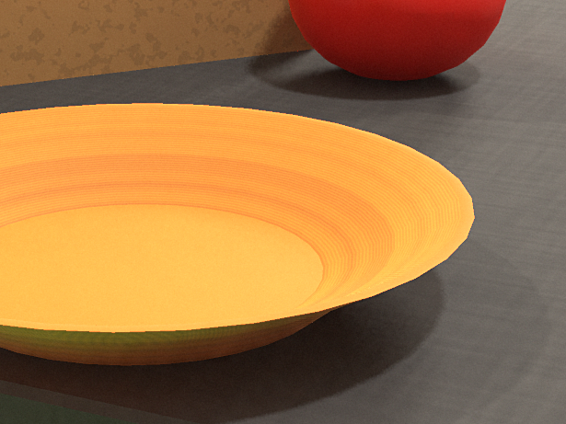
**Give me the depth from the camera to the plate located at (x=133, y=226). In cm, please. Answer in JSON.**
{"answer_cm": 42.8}

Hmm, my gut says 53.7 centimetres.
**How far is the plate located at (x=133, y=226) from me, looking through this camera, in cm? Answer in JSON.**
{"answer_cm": 42.8}

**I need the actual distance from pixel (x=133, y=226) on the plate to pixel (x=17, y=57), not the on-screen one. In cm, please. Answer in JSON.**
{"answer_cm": 16}

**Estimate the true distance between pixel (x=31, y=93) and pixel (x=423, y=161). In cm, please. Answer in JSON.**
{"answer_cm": 18.3}

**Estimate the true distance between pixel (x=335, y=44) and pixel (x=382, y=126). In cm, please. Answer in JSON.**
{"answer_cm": 4.4}

